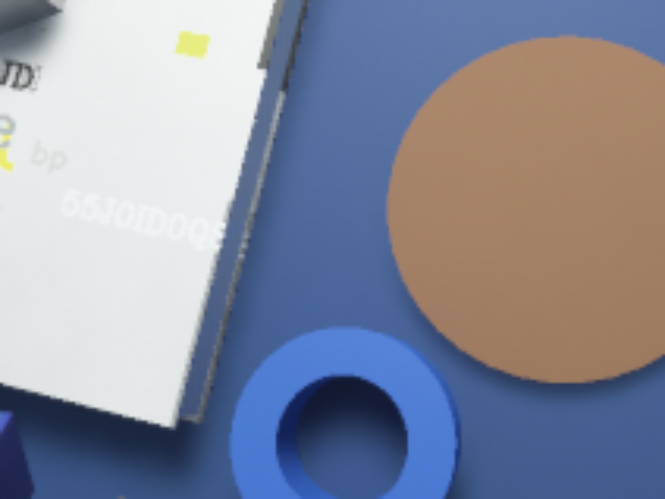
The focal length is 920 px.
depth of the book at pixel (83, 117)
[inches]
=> 9.6
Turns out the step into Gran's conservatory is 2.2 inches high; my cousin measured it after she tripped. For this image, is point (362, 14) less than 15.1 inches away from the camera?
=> yep
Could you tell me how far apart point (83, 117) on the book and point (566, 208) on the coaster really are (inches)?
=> 5
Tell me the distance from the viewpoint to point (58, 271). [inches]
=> 9.4
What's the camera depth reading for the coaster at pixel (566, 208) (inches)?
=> 9
